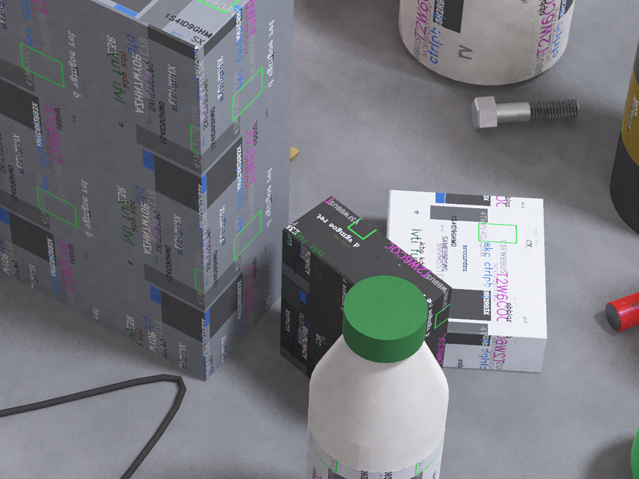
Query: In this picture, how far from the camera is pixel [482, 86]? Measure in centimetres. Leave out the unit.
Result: 101.1
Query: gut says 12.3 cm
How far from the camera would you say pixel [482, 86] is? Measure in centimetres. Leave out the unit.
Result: 101.1
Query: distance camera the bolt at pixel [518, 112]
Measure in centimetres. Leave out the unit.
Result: 98.3
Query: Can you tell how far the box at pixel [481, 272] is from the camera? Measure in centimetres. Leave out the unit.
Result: 89.2
